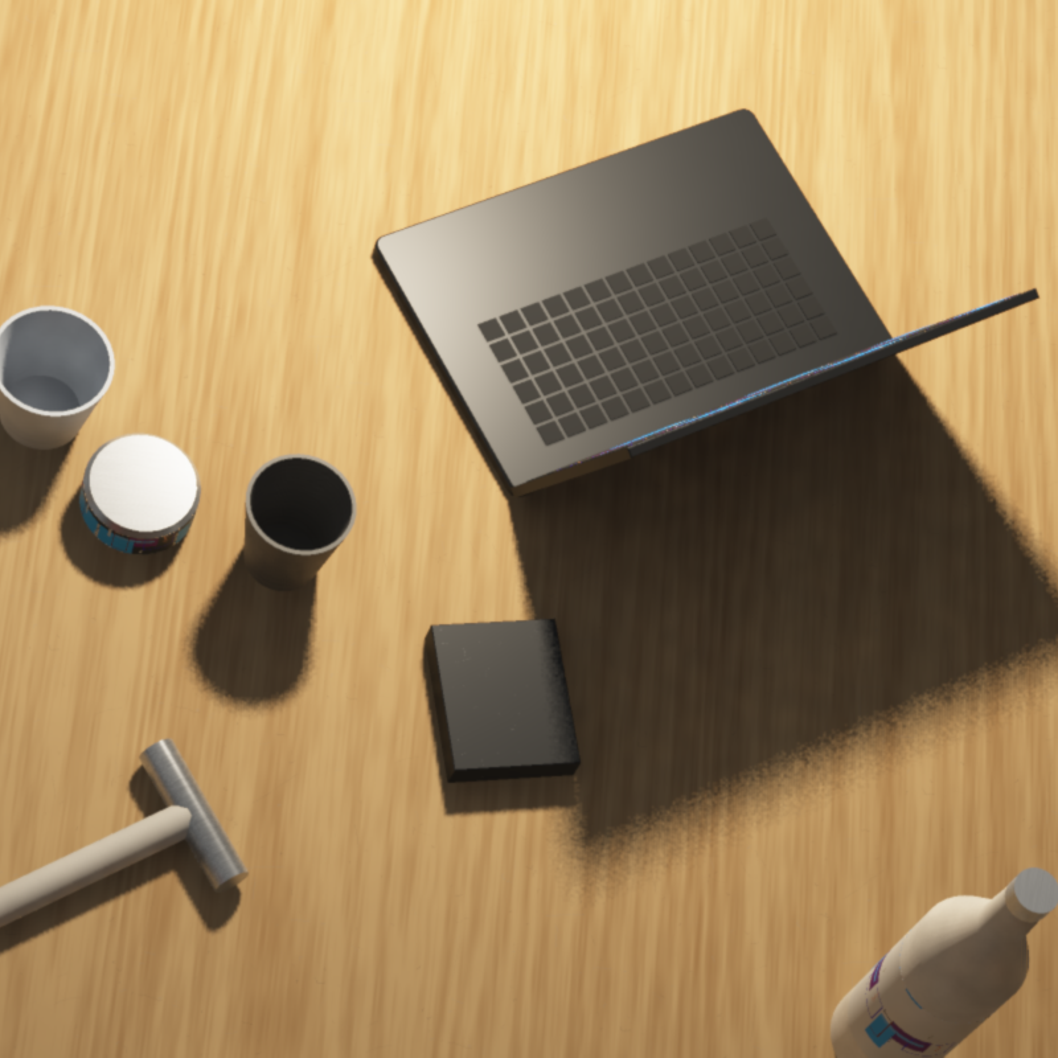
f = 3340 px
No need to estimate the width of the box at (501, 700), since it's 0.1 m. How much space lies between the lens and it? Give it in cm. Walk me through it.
True size = 10.0 cm, as given
Edges: (437, 710), (566, 689)
Size in pixels = √((566 - 437)² + (710 - 689)²) = 131 px
Distance from the camera = focal length · true size / size in pixels = 3340 · 10.0 / 131 = 255.0 cm
